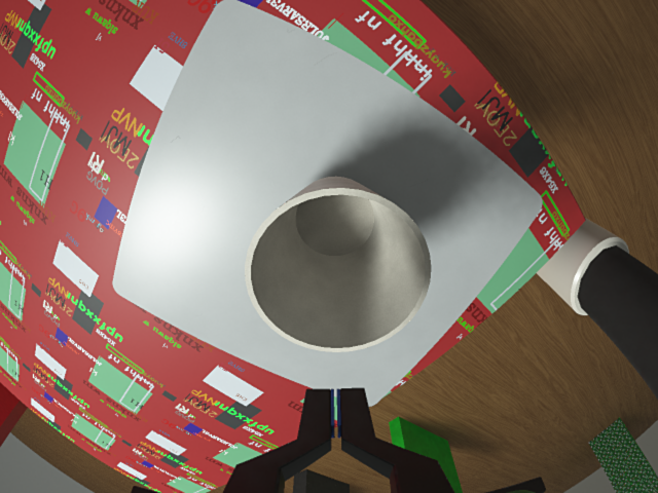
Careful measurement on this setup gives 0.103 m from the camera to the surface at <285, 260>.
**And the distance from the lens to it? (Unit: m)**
0.103

